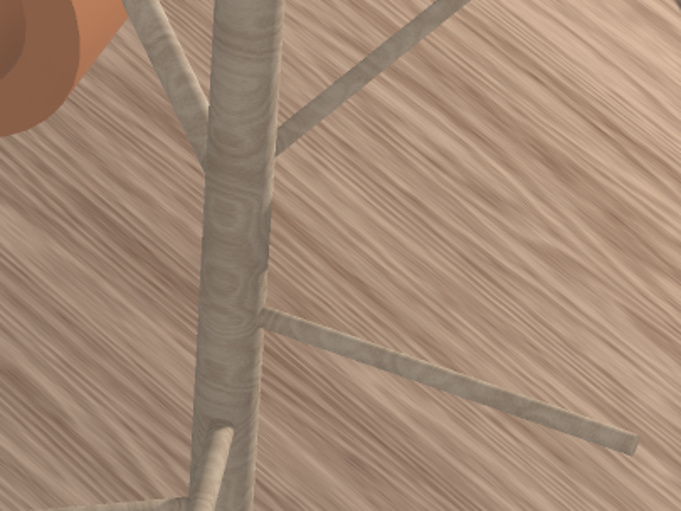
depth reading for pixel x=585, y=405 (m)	2.05
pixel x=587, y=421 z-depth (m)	1.61
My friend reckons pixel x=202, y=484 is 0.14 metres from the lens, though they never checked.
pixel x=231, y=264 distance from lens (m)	1.62
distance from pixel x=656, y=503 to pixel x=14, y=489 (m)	0.22
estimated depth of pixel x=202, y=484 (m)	1.64
